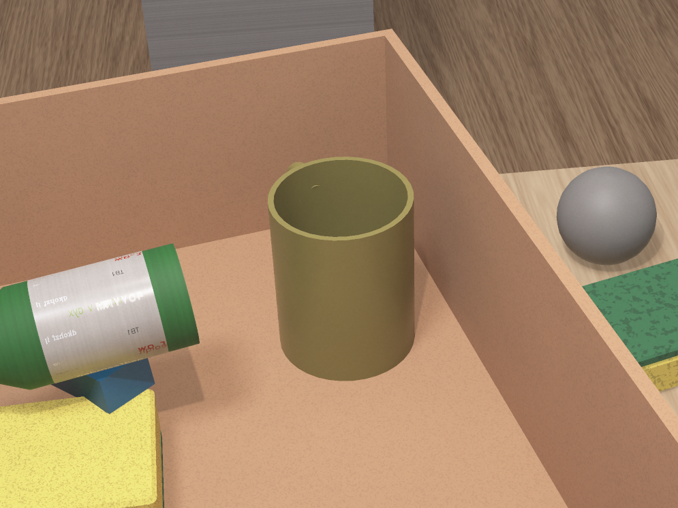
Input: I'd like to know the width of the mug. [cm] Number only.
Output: 7.1
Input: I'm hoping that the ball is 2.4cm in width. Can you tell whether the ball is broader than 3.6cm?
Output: yes
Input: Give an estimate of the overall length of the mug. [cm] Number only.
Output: 11.7
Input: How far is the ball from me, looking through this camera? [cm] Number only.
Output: 71.6
